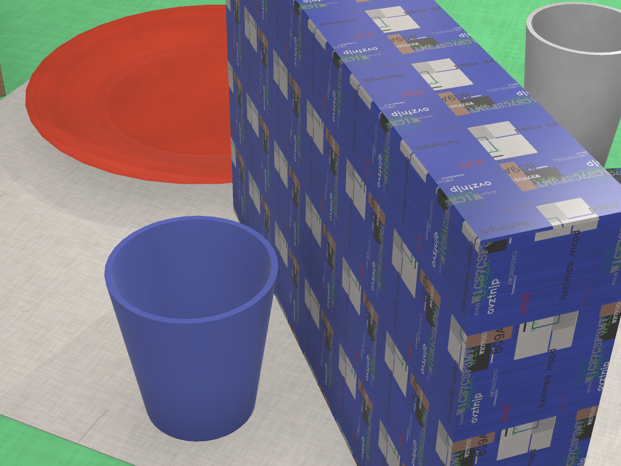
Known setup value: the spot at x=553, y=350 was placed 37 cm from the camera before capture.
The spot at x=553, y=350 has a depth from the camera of 37 cm.
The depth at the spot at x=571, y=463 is 41.3 cm.
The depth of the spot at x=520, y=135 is 37.9 cm.
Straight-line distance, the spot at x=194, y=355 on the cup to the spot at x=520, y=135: 18.2 cm.
